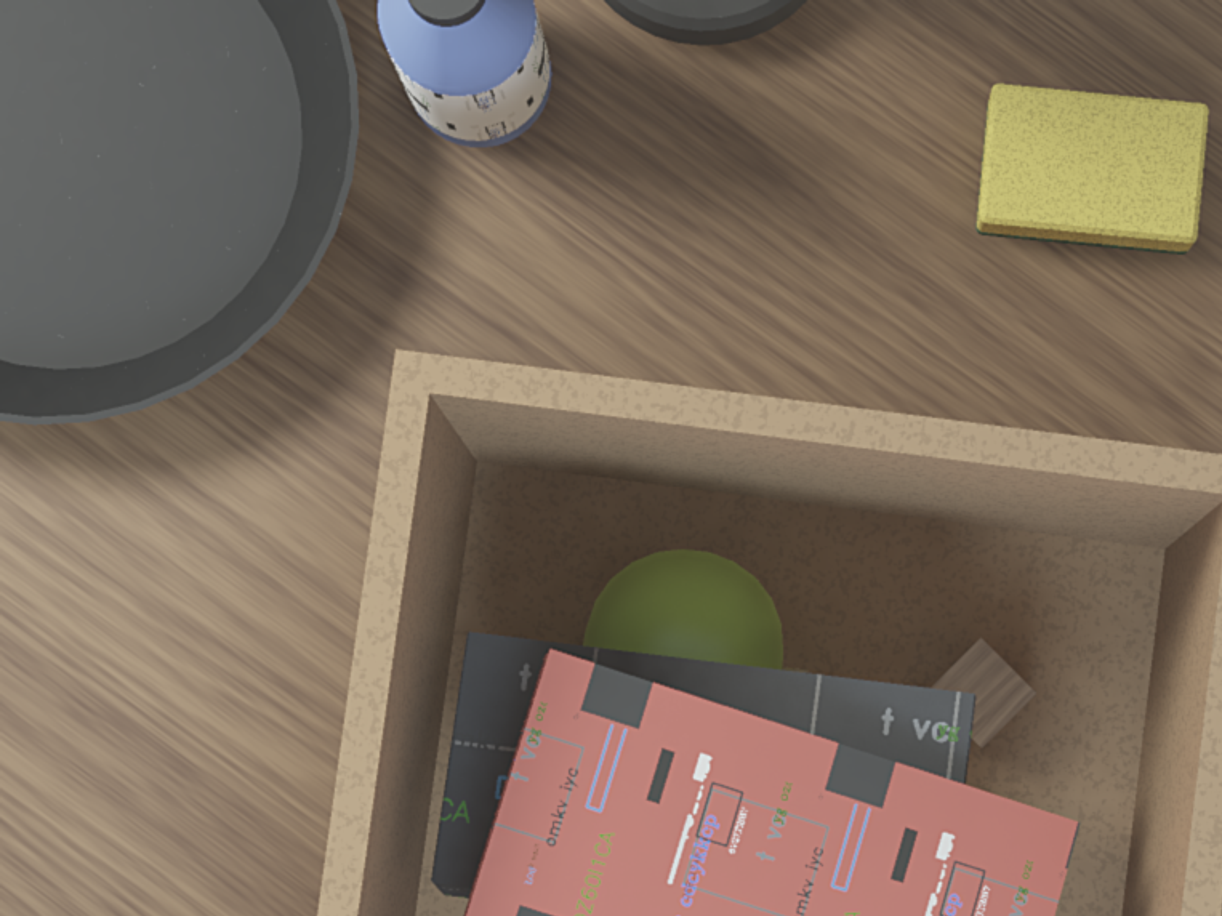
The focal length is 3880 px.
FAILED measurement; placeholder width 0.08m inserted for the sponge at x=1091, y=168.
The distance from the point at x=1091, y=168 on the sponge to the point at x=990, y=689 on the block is 0.21m.
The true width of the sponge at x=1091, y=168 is 0.06m.
